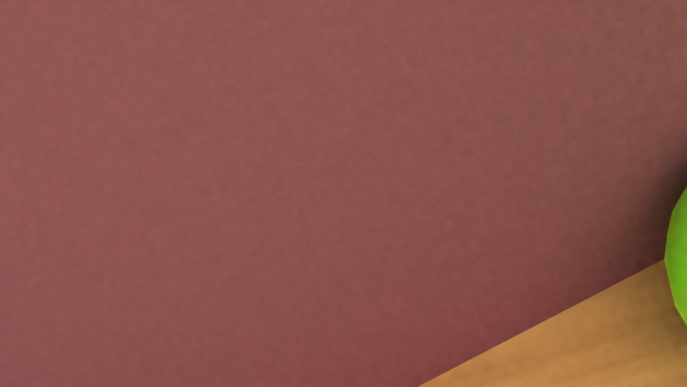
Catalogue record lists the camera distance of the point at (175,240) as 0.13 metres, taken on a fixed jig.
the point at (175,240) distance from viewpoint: 0.13 metres
